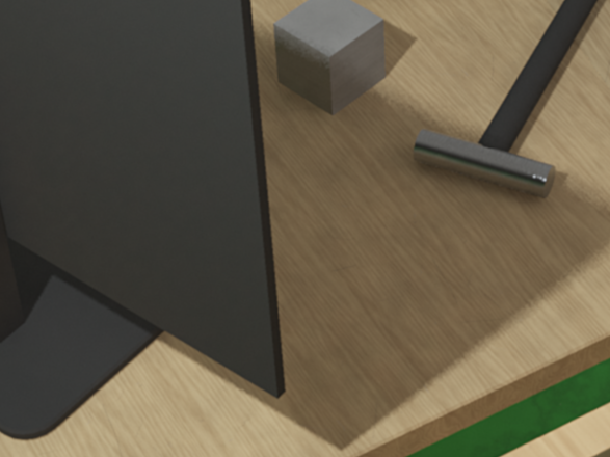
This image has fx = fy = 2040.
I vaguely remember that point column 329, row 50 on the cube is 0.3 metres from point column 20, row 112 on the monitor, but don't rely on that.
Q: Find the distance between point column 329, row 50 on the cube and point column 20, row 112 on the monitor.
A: 0.4 metres.
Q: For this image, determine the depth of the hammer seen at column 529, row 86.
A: 1.6 metres.
